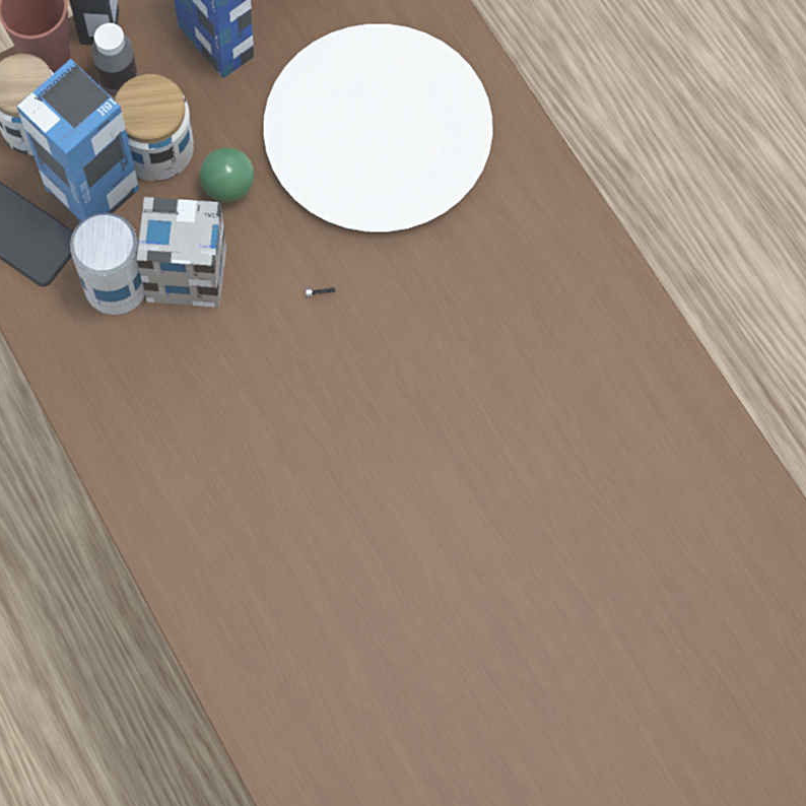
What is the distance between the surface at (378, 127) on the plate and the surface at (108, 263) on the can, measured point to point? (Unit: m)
0.35 m
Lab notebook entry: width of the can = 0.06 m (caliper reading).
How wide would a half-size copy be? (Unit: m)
0.03 m
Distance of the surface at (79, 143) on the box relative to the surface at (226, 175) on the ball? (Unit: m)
0.2 m
